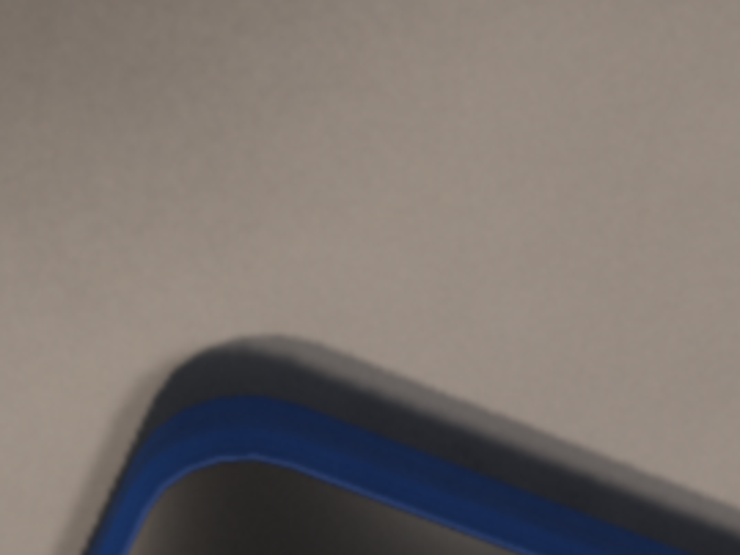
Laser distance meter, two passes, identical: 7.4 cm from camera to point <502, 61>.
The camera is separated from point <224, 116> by 7.5 cm.
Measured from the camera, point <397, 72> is 7.4 cm away.
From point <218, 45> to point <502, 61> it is 1.5 cm.
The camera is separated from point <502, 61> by 7.4 cm.
